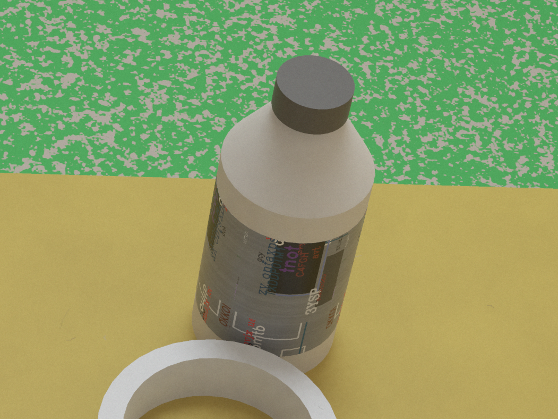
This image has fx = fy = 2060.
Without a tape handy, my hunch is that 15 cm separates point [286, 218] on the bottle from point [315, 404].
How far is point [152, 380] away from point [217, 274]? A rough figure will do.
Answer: Approximately 5 cm
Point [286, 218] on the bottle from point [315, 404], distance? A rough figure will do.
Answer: Approximately 8 cm
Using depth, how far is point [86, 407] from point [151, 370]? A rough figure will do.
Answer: Approximately 3 cm
